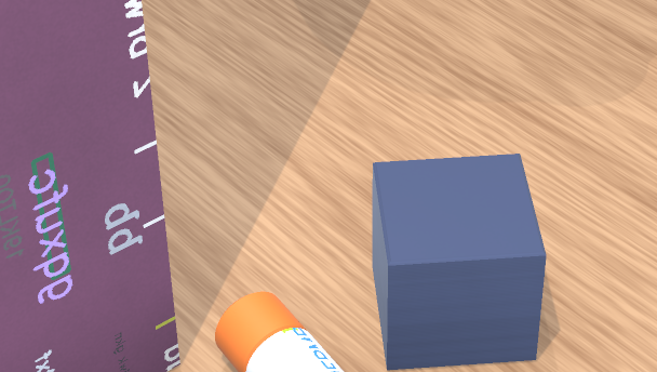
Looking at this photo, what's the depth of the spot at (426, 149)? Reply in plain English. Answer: The spot at (426, 149) sits about 16.7 inches away.
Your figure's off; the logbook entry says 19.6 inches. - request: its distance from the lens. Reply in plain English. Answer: The depth is 19.6 inches.
